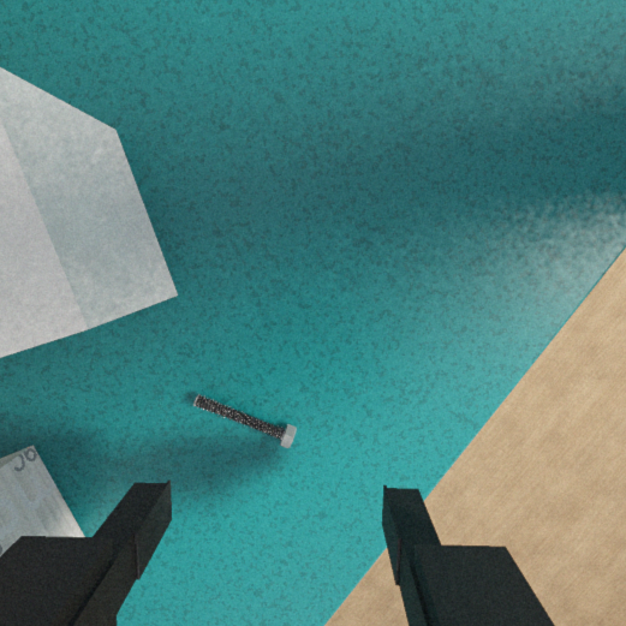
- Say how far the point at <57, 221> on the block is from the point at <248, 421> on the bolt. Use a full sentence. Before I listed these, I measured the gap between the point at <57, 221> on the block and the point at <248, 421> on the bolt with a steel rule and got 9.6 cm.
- As the crow flies, the point at <57, 221> on the block to the point at <248, 421> on the bolt is 9.6 cm.
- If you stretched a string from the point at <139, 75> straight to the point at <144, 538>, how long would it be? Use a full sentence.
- The point at <139, 75> and the point at <144, 538> are 14.7 cm apart.
